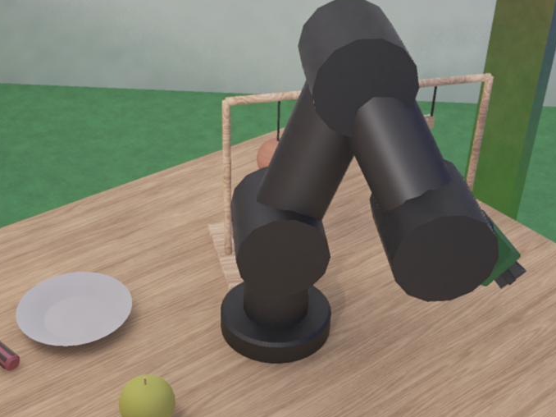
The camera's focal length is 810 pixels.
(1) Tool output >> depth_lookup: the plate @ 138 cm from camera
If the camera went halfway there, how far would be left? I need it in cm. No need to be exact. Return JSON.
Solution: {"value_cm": 69}
